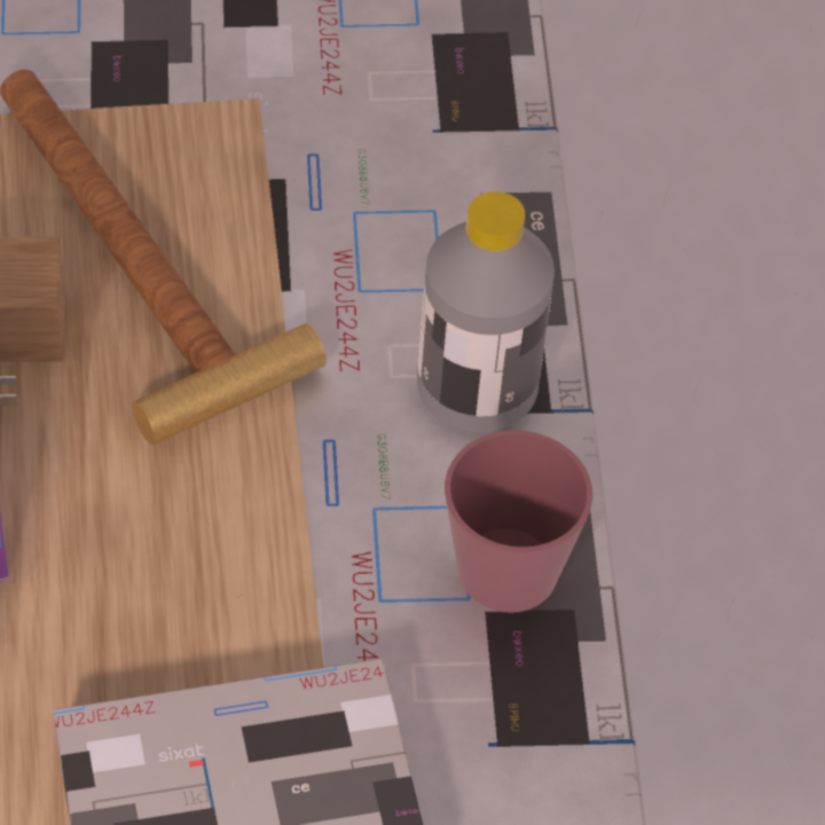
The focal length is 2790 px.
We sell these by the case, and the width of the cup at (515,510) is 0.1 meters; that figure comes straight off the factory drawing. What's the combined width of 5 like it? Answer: 0.5 meters
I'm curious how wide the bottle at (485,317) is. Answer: About 0.09 meters
